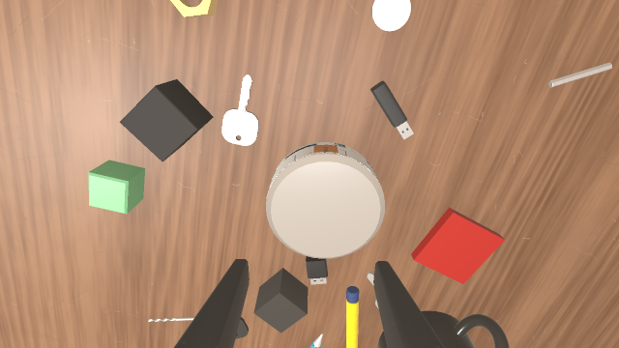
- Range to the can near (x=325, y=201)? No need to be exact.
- 0.22 m
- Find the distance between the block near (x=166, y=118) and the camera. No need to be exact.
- 0.2 m
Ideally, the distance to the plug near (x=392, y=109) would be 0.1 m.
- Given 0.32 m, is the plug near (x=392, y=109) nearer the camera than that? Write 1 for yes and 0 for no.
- 1
